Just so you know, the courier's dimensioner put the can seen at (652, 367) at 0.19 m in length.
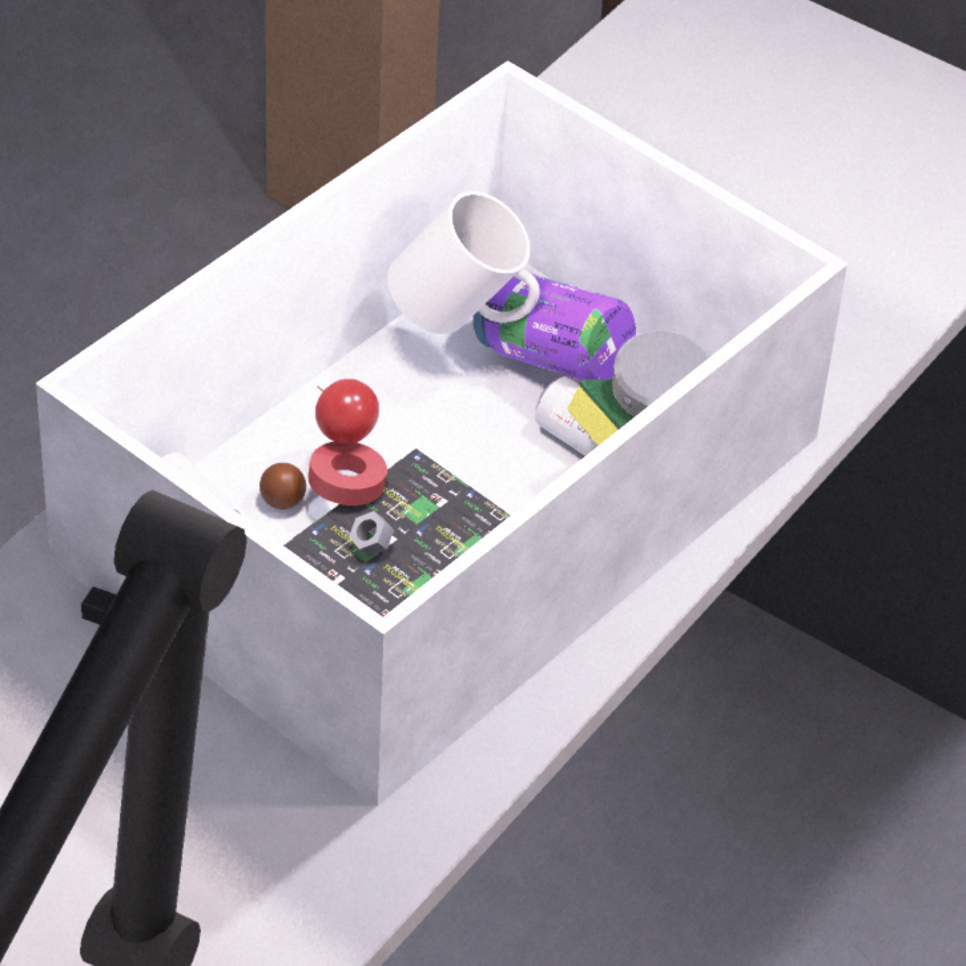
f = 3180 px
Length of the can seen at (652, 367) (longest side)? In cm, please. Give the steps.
True span = 19.0 cm (as stated)
Answer: 19.0 cm
